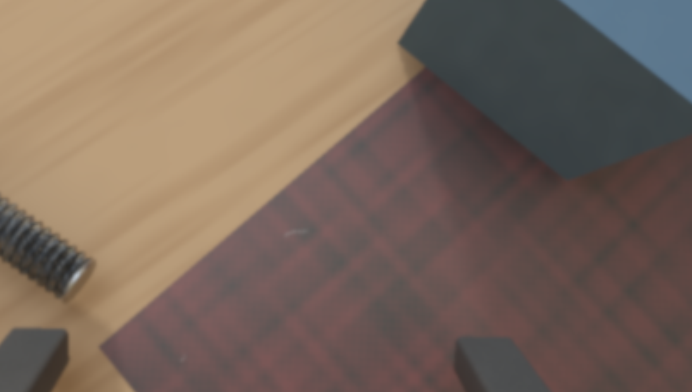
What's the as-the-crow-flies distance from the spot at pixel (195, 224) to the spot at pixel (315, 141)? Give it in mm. roughly 30 millimeters
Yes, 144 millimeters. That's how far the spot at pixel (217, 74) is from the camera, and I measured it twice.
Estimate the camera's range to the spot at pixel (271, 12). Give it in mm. roughly 148 millimeters
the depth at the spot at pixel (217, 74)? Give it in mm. 144 millimeters
